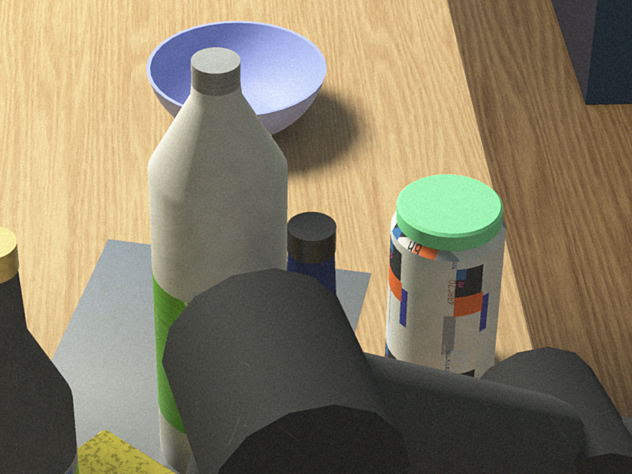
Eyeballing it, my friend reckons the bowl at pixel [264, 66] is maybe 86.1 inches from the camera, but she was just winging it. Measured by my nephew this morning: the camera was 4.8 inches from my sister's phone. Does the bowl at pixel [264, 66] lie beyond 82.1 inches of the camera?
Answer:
no
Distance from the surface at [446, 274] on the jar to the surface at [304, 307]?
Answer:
25.4 inches
